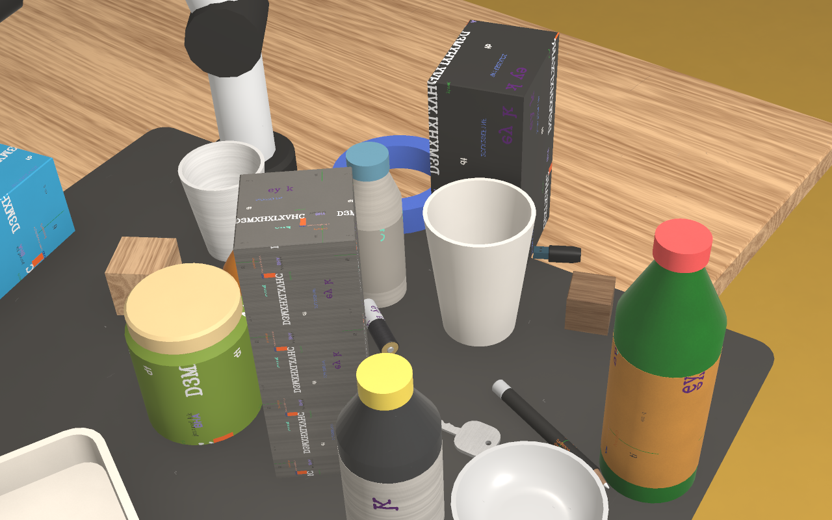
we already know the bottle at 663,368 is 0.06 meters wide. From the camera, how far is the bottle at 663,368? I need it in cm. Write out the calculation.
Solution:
Physical size = 6.0 cm (your figure)
Endpoints: (611, 350), (717, 371)
Apparent size = sqrt((717 - 611)**2 + (371 - 350)**2) = 108 px
Focal length ~ 1080 px
Distance from the camera = focal length * physical size / apparent size = 1080 * 6.0 / 108 = 60.0 cm
